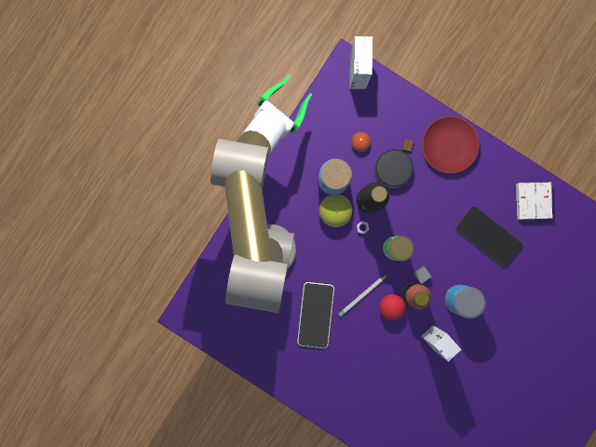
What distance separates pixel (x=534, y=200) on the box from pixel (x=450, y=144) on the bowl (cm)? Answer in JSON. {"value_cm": 22}
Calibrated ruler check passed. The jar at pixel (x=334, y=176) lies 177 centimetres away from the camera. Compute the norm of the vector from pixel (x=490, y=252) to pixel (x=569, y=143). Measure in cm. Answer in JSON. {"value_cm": 90}
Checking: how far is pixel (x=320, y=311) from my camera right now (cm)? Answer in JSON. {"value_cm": 189}
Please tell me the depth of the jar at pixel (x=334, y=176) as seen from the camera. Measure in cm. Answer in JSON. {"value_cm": 177}
